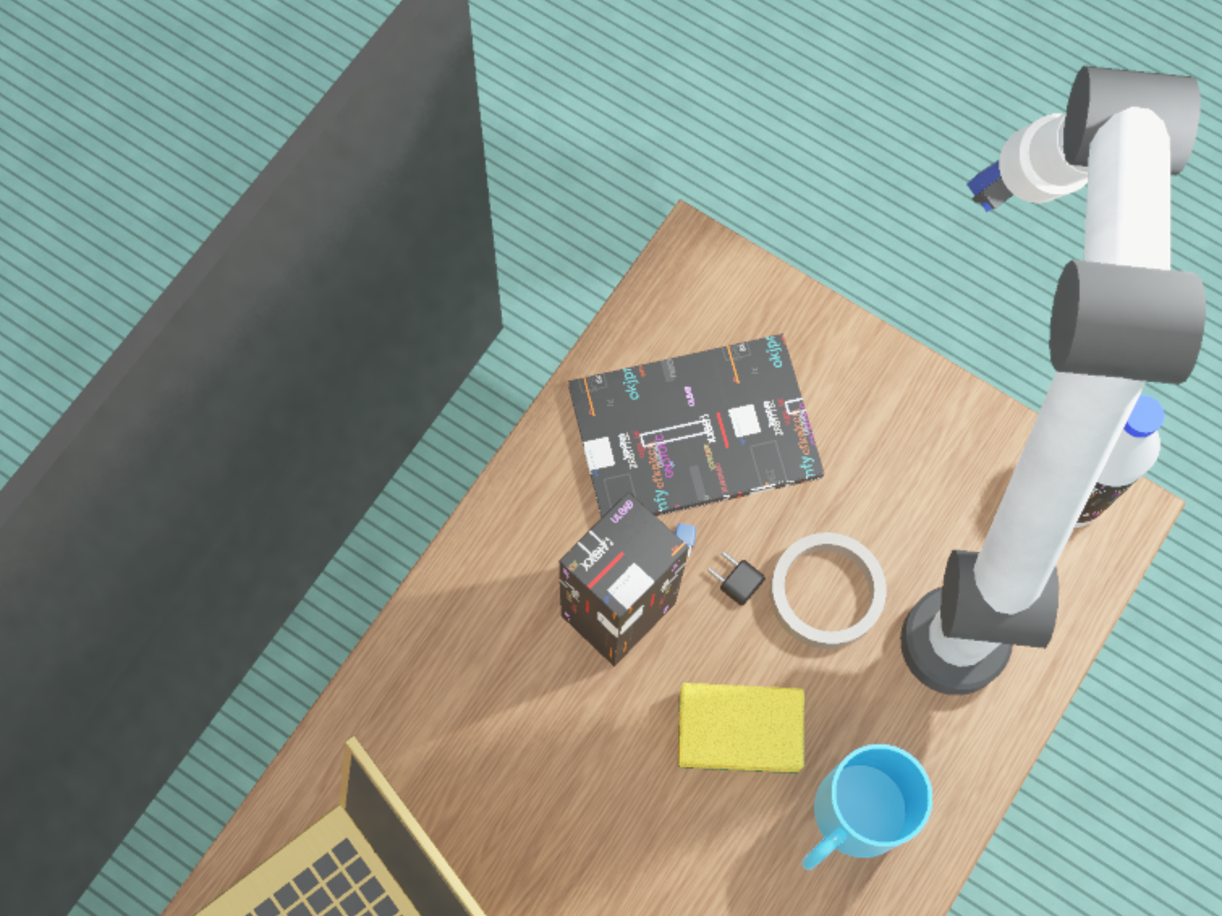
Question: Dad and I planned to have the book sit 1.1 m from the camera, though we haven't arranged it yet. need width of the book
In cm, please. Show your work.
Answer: Depth ≈ 148.1 cm
Endpoints: (679, 357), (712, 502)
Span in pixels = sqrt((712 - 679)^2 + (502 - 357)^2) = 149 px
Focal length ≈ 1690 px
Actual span = depth * span in pixels / focal length = 148.1 * 149 / 1690 = 13.1 cm
